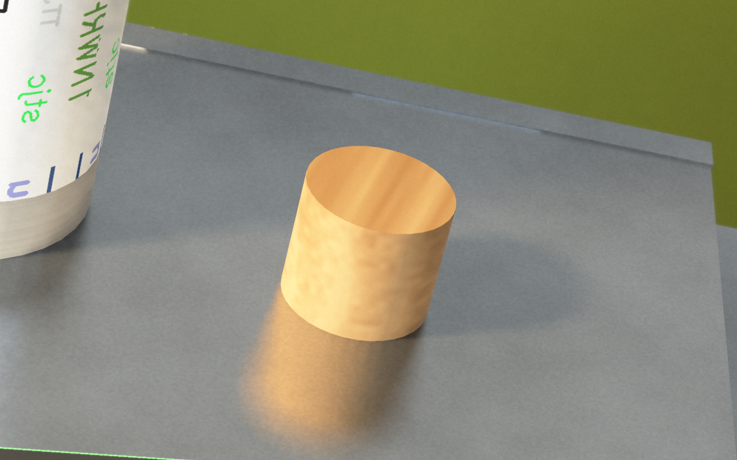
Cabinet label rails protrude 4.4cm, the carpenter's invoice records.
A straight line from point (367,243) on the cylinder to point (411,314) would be 2.4cm long.
